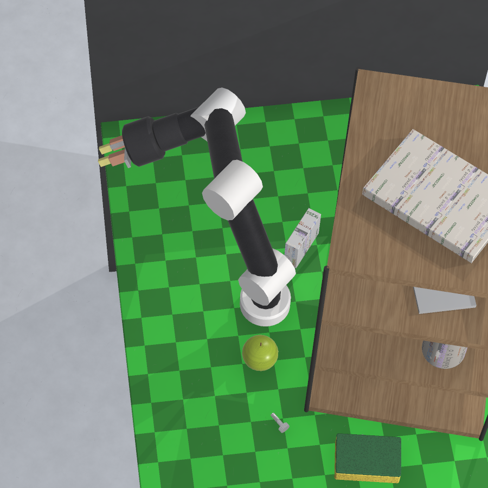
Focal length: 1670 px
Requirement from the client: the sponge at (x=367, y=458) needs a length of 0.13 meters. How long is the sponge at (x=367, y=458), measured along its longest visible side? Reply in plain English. My estimate is 0.11 meters.
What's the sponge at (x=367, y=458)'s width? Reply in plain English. I'd estimate 0.08 meters.
